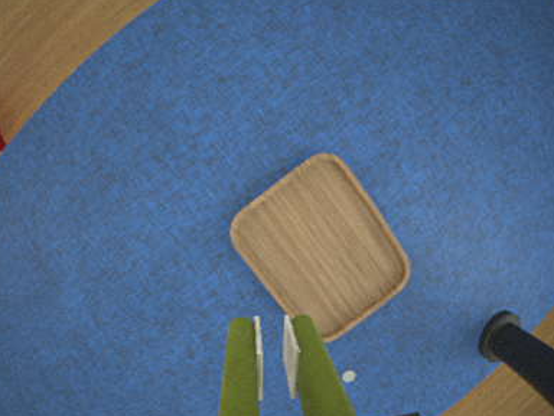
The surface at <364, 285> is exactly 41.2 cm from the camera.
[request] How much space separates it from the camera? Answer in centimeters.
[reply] The answer is 41.2 cm.
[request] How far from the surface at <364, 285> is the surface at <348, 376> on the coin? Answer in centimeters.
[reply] Straight line: 14.5 cm.
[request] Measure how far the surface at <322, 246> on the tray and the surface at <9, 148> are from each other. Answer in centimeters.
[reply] It comes to 50.4 cm.
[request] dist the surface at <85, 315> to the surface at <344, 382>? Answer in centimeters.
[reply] 40.4 cm
